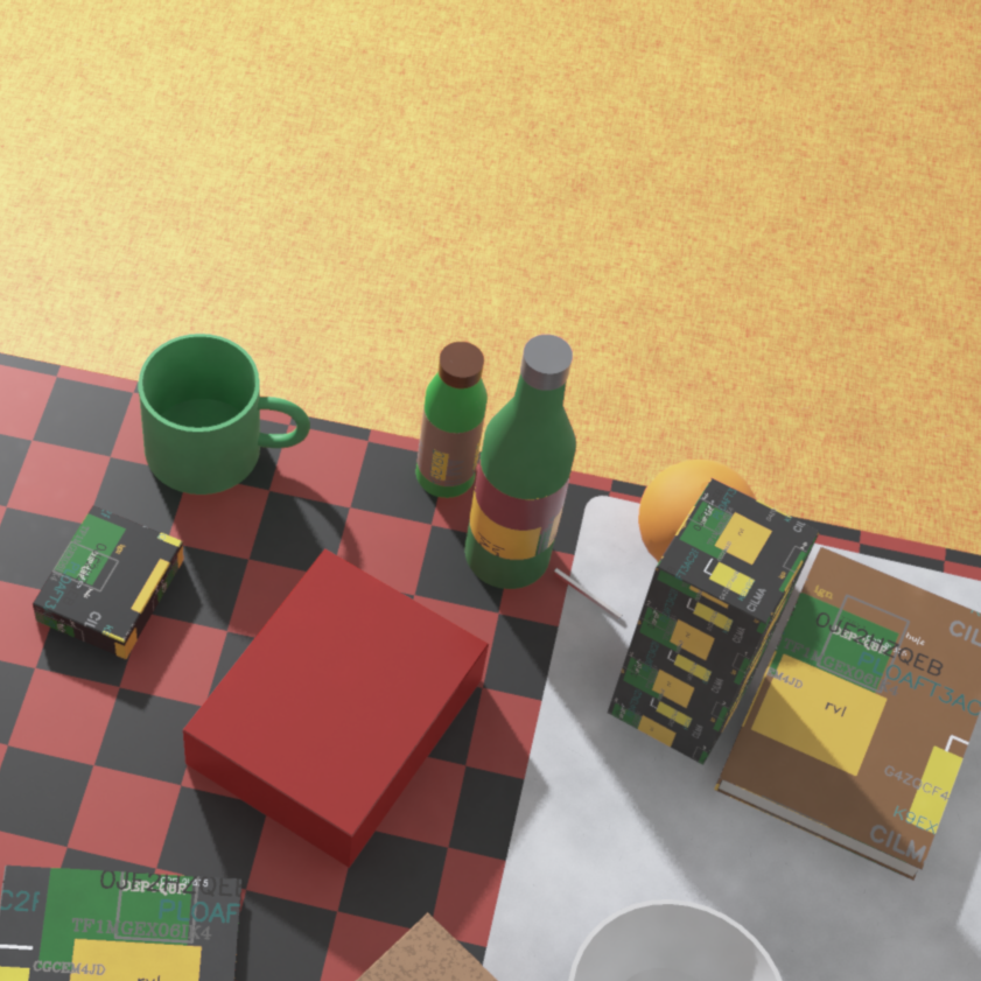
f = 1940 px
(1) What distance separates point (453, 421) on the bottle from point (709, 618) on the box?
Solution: 248 mm
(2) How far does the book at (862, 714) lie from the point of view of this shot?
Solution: 1281 mm
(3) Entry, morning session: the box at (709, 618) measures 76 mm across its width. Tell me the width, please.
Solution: 76 mm
